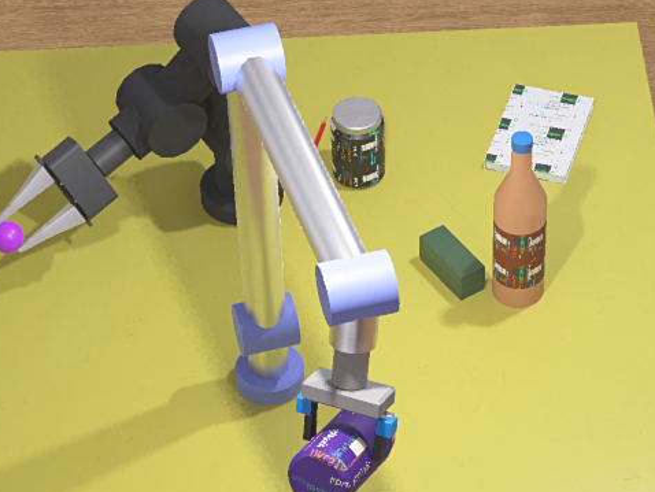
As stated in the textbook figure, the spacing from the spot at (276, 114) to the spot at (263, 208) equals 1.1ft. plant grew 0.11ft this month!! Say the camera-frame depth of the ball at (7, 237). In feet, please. 14
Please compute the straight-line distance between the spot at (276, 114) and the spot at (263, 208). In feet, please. 1.1
